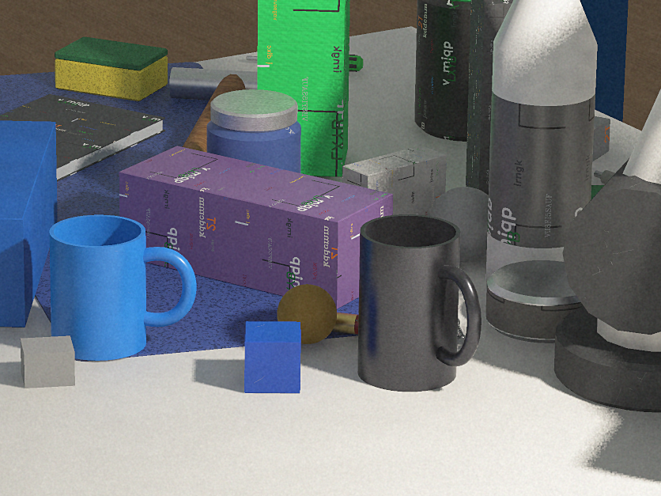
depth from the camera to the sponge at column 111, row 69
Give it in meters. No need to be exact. 2.9 metres
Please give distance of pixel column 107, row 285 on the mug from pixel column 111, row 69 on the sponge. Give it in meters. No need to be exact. 0.6 metres
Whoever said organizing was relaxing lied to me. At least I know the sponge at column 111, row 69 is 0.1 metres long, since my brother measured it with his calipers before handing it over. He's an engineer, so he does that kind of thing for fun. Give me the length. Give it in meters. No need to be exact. 0.1 metres
